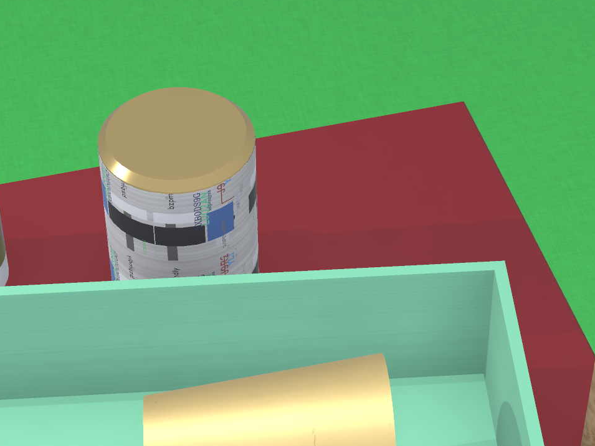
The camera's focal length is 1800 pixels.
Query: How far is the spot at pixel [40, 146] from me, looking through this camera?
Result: 2395 mm.
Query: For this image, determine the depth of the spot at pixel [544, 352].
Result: 891 mm.
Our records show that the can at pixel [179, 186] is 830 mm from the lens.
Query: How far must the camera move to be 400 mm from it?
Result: 430 mm.
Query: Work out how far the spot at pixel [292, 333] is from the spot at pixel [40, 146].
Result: 1610 mm.
